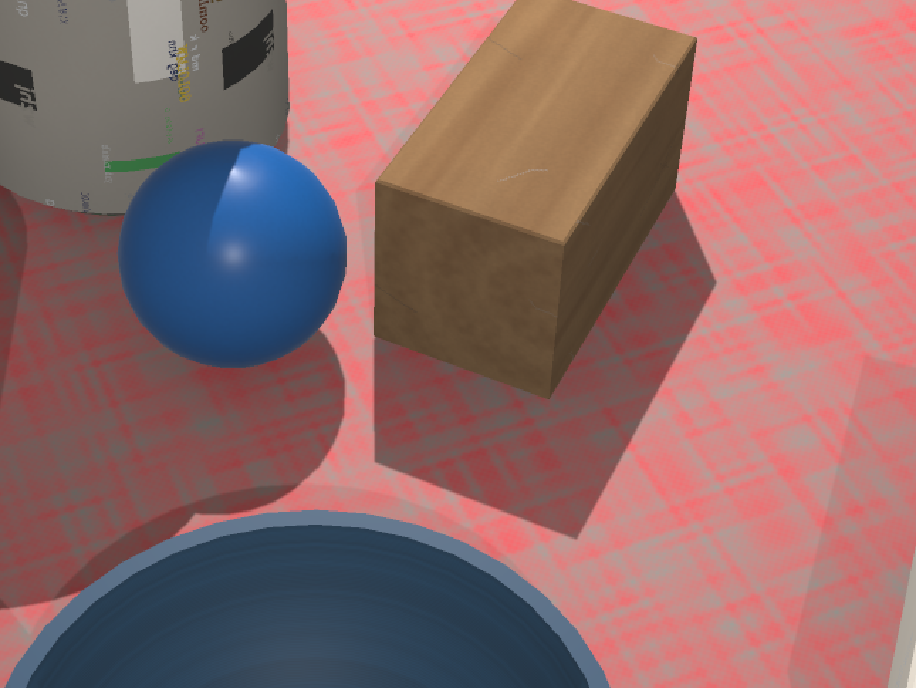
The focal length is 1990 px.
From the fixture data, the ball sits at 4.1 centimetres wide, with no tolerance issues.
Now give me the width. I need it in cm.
4.1 centimetres

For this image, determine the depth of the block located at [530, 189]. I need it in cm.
35.6 centimetres

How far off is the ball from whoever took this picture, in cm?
34.8 centimetres

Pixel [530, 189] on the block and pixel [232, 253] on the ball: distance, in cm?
5.4 centimetres

